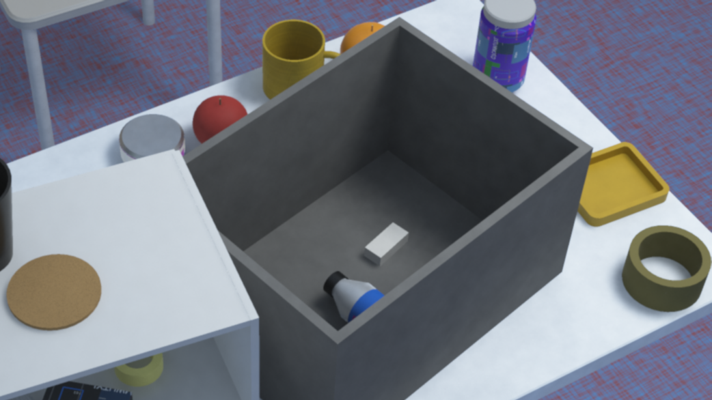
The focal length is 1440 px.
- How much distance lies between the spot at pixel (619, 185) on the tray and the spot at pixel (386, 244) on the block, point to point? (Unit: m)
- 0.33 meters
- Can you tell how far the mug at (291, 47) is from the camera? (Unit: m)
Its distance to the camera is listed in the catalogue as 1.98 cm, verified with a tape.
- 1.98 cm can't be right. It looks like about 1.98 meters.
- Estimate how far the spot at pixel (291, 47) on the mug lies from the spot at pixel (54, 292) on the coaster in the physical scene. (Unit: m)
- 0.78 meters
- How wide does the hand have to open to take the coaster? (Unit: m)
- 0.08 meters
